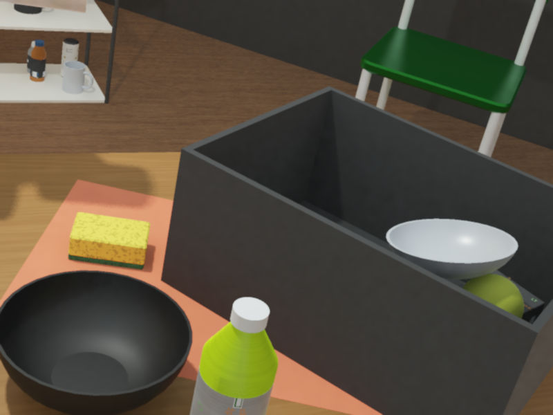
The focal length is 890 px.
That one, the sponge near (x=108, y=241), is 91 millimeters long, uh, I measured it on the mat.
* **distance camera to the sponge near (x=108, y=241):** 1076 millimeters
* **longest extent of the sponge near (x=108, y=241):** 91 millimeters
